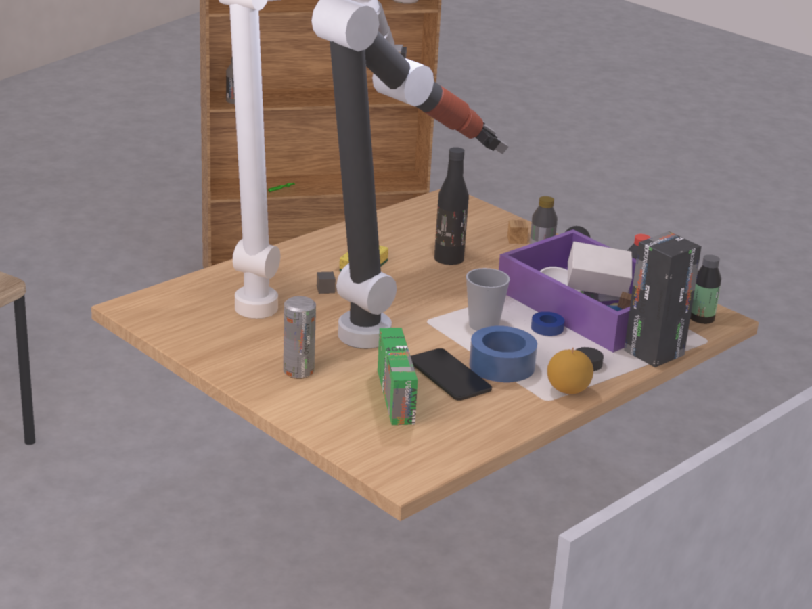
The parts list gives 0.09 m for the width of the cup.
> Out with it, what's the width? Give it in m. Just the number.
0.09
